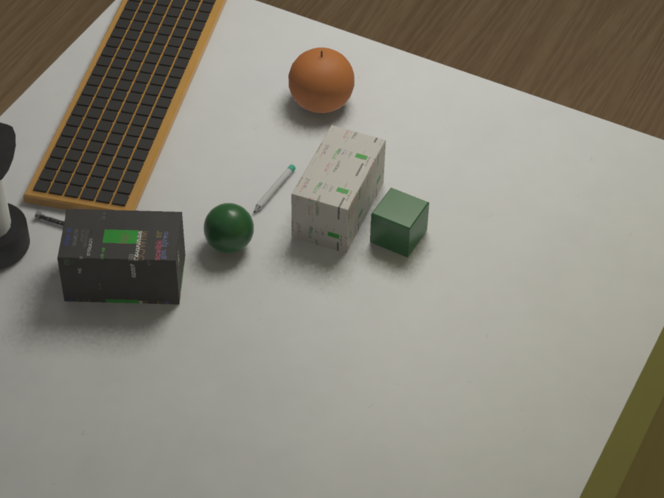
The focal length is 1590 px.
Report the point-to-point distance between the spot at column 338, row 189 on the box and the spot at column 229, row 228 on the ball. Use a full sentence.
A straight line from the spot at column 338, row 189 on the box to the spot at column 229, row 228 on the ball would be 0.4 feet long.
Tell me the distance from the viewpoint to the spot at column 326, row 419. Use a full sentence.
The camera sees the spot at column 326, row 419 at a depth of 5.4 feet.
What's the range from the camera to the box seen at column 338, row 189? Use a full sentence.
Relative to the camera, the box seen at column 338, row 189 sits at a depth of 5.8 feet.
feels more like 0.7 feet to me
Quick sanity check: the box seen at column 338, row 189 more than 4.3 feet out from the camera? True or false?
true
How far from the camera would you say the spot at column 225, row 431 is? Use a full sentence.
In camera coordinates, the spot at column 225, row 431 has a depth of 5.3 feet.
